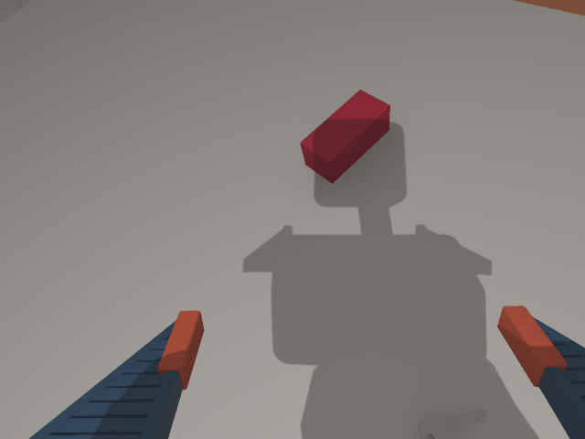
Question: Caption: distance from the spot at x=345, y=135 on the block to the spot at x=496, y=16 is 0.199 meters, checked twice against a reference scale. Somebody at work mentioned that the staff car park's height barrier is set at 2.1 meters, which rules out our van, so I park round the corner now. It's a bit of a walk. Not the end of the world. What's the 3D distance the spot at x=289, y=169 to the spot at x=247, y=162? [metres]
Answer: 0.037 meters

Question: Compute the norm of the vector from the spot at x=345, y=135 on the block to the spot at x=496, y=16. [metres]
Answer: 0.199 meters

